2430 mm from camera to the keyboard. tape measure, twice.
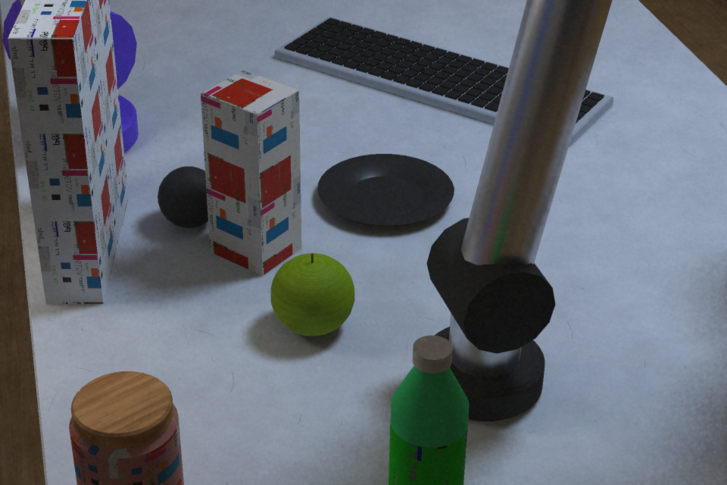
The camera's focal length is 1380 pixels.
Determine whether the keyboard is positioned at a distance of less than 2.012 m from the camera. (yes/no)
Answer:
no
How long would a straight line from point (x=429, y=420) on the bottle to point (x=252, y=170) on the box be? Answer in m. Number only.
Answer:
0.559
